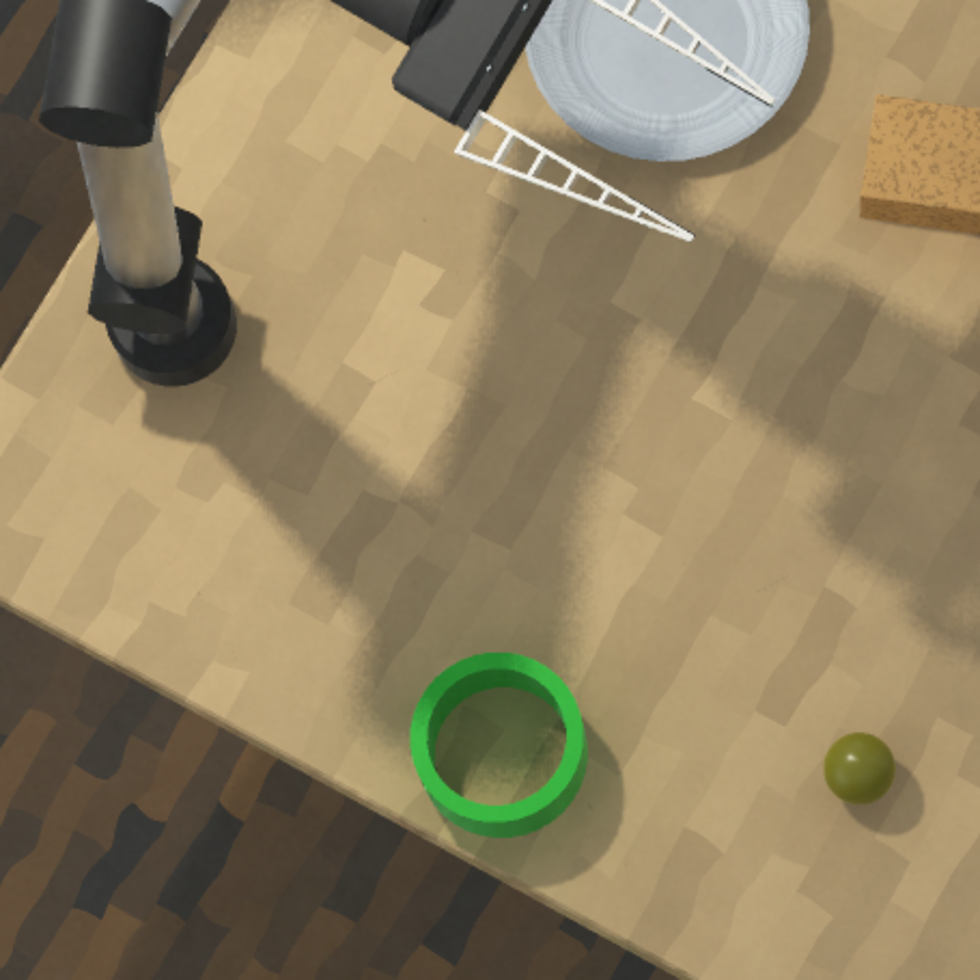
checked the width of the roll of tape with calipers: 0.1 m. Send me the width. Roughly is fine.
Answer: 0.1 m
